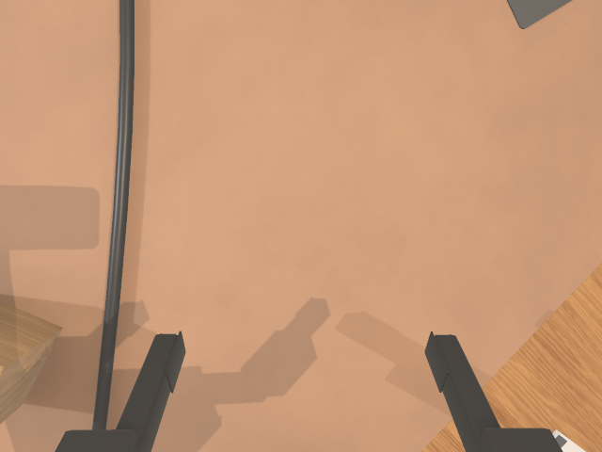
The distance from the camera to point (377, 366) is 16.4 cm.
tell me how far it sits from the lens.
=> 16.4 cm
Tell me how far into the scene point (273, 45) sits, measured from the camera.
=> 14.8 cm
